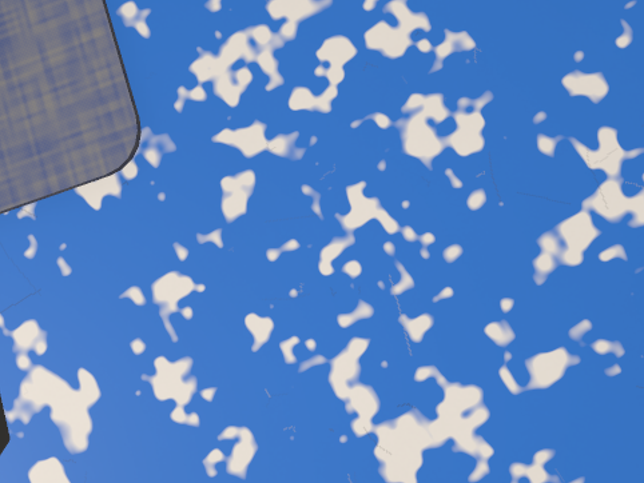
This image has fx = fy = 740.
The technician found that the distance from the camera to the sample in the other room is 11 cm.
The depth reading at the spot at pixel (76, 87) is 16 cm.
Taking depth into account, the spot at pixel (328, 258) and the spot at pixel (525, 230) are 4 cm apart.
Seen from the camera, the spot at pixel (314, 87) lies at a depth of 15.4 cm.
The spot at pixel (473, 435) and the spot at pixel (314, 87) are 7.7 cm apart.
